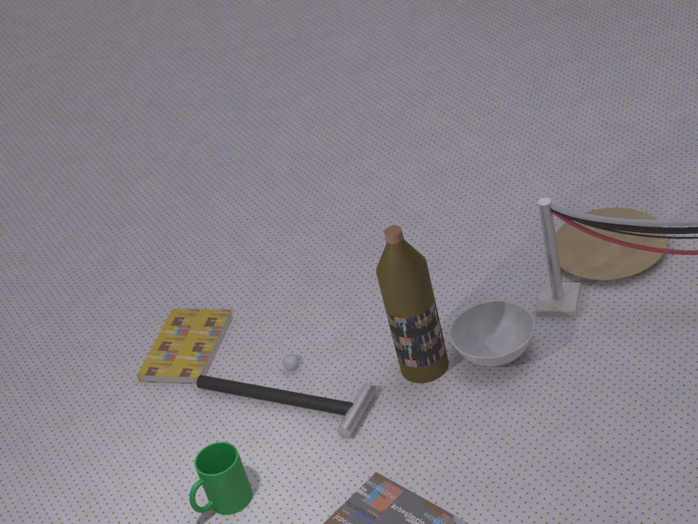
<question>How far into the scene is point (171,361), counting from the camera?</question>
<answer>253 centimeters</answer>
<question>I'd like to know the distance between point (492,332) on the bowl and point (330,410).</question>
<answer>33 centimeters</answer>
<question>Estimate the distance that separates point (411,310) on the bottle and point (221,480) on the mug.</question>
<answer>43 centimeters</answer>
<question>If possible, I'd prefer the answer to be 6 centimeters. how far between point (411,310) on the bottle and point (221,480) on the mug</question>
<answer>43 centimeters</answer>
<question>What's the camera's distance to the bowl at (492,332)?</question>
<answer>242 centimeters</answer>
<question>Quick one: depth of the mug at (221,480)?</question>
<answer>216 centimeters</answer>
